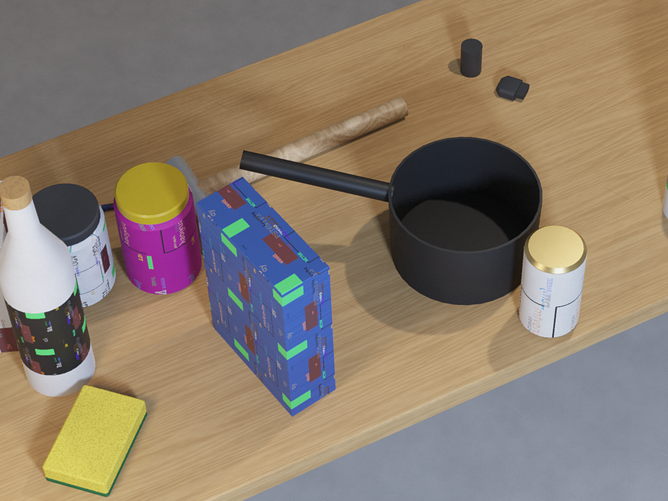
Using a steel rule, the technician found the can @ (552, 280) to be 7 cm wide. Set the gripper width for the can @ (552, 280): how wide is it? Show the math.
Actual size = 7.0 cm (your figure)
So the width is 7.0 cm.
